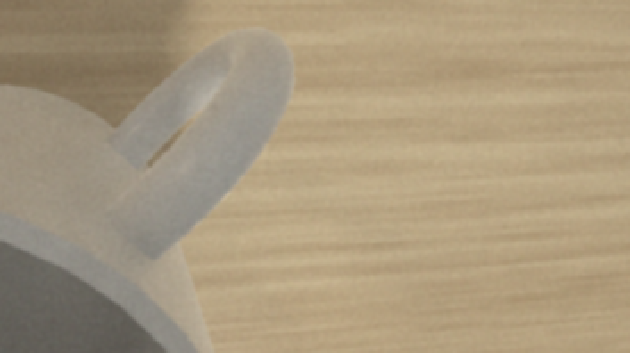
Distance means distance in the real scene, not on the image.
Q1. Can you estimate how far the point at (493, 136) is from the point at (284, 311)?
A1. Around 7.7 centimetres.

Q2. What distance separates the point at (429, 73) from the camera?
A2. It's 19 centimetres away.

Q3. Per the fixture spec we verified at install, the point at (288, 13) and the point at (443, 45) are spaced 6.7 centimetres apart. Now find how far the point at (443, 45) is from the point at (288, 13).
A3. The stated value is 6.7 centimetres.

